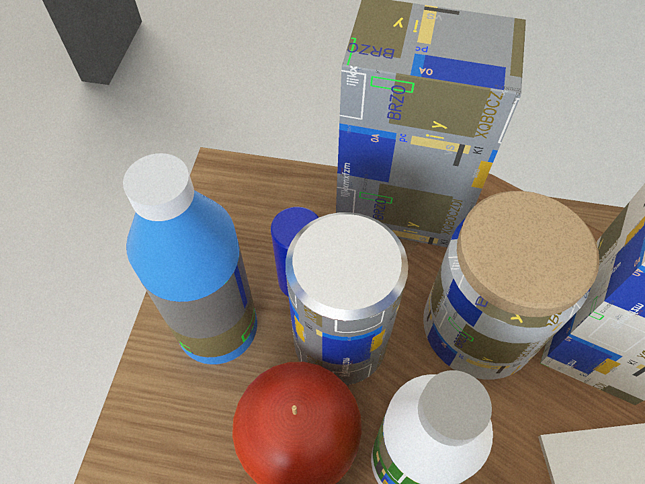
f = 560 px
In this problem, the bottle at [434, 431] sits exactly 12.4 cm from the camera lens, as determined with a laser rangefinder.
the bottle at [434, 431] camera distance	12.4 cm
